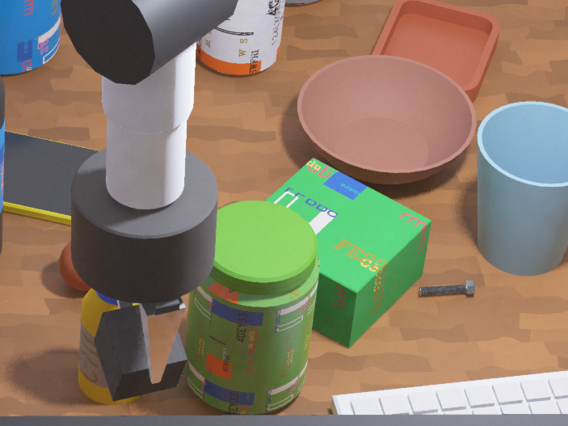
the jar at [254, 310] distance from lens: 163 cm.
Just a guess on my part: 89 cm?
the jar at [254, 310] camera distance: 163 cm.
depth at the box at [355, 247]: 175 cm.
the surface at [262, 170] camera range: 188 cm.
